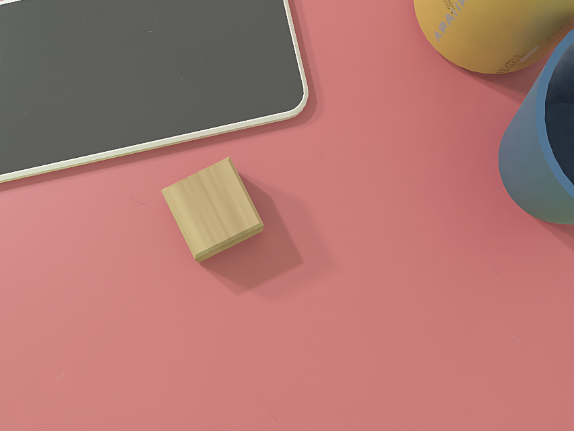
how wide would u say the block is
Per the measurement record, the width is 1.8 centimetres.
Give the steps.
Real size ~ 1.8 cm, as given
Answer: 1.8 cm
